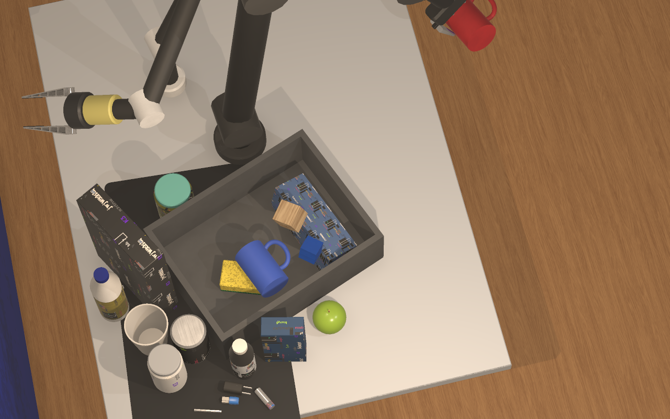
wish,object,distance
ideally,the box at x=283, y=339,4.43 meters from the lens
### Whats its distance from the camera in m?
3.41 meters.

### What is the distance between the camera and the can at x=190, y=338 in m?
3.45 meters.

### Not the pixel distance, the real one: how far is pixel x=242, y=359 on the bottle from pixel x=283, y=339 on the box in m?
0.1 meters.

